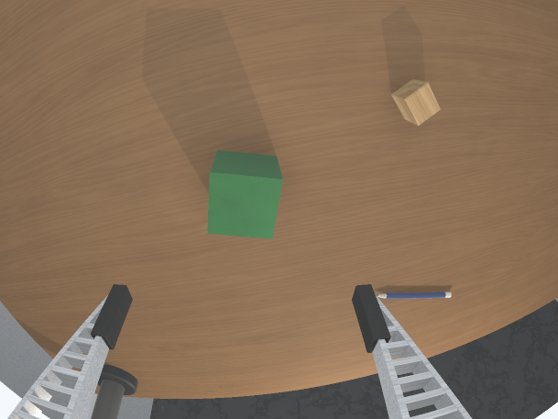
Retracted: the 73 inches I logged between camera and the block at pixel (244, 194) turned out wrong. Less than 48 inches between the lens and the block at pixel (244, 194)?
Yes.
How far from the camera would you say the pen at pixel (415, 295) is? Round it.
13 inches.
